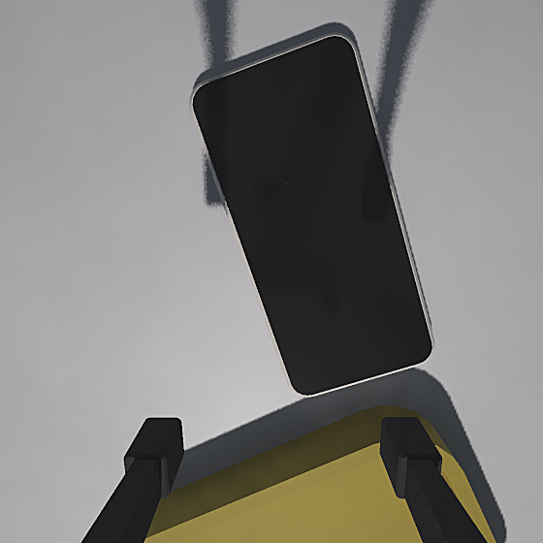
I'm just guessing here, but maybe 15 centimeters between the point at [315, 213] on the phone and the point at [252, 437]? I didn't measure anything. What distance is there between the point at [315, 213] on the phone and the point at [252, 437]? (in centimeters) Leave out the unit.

12

